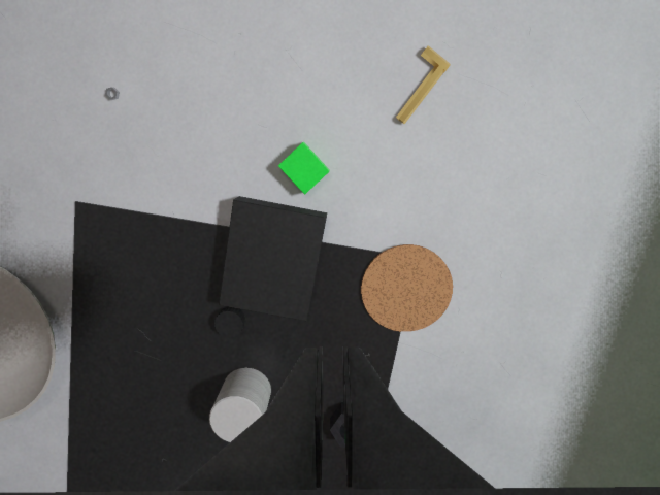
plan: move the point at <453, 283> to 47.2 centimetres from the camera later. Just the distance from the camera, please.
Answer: It's about 43.5 centimetres away.
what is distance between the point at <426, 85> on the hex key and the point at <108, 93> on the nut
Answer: Looks like 27.8 centimetres.
